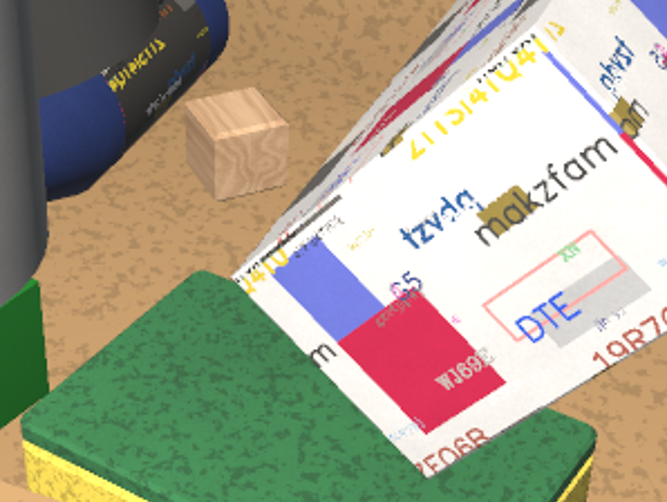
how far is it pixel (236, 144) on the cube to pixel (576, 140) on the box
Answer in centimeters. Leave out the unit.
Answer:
20.2
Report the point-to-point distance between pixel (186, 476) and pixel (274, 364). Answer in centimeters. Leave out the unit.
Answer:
4.3
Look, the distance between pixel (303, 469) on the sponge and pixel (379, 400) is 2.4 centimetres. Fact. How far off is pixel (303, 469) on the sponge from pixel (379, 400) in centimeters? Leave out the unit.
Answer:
2.4
